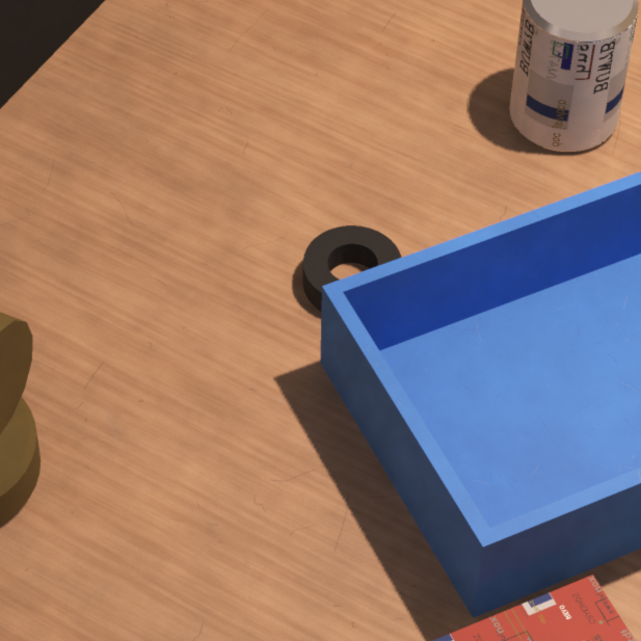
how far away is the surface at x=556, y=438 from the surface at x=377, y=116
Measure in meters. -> 0.289 meters
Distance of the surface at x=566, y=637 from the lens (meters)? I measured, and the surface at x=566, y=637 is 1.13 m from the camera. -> 1.13 meters
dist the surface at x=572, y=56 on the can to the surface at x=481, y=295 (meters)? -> 0.166 meters
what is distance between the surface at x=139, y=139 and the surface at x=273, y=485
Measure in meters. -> 0.294 meters
